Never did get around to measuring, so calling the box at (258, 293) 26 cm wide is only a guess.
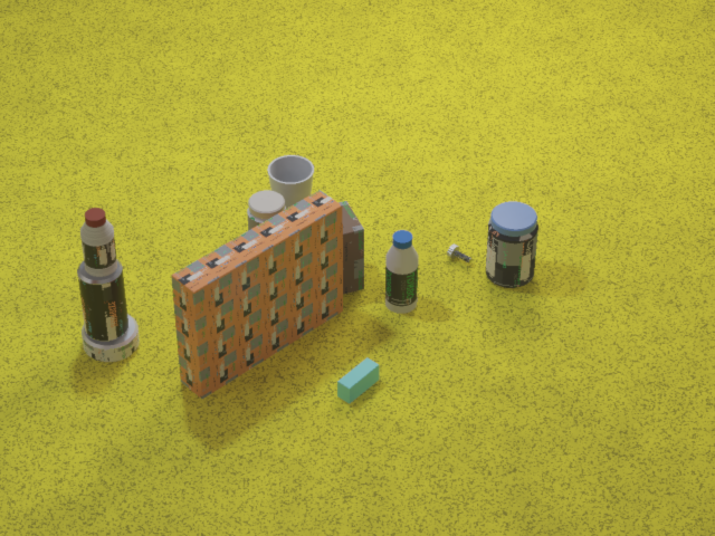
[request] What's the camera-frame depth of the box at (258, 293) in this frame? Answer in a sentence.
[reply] The depth at the box at (258, 293) is 262 cm.
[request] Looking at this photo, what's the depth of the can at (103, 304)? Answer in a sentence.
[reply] The can at (103, 304) has a depth from the camera of 264 cm.
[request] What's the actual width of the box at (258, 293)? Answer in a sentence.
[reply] The box at (258, 293) has a width of 29 cm.
